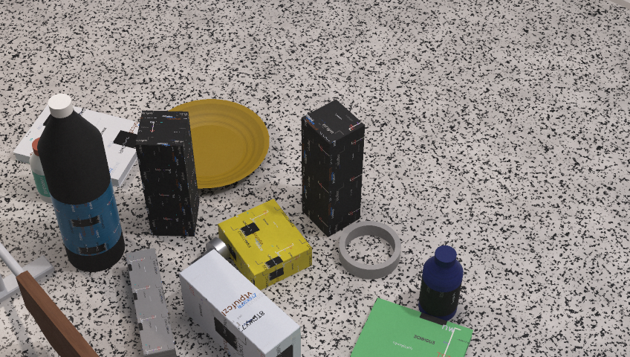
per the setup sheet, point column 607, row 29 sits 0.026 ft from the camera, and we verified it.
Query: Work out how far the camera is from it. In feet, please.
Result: It looks closer to 6.4 ft, so I'd double-check that 0.026 ft.
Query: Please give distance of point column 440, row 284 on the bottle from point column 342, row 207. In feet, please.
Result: approximately 0.7 ft
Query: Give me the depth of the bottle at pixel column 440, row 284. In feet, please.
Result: approximately 4.7 ft
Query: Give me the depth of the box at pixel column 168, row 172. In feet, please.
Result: approximately 4.9 ft
